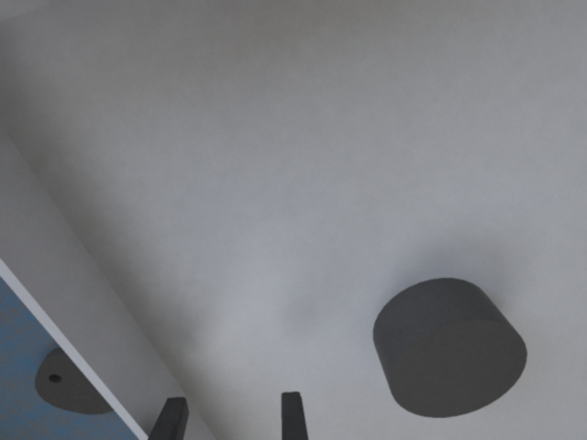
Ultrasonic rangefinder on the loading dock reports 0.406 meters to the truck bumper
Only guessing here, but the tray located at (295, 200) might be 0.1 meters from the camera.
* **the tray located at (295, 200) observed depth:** 0.098 meters.
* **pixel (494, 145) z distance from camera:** 0.096 meters.
